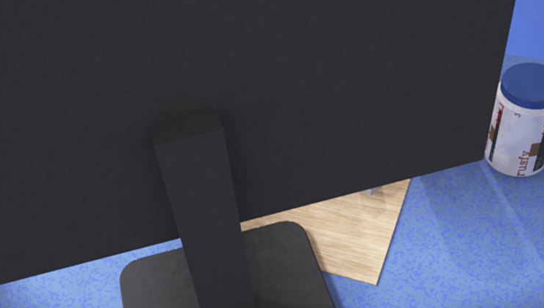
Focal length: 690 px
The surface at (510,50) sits 231 centimetres from the camera.
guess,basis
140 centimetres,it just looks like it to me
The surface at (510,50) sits 231 centimetres from the camera.
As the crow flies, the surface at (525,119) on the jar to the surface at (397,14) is 31.2 centimetres.
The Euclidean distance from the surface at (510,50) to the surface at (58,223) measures 202.2 centimetres.
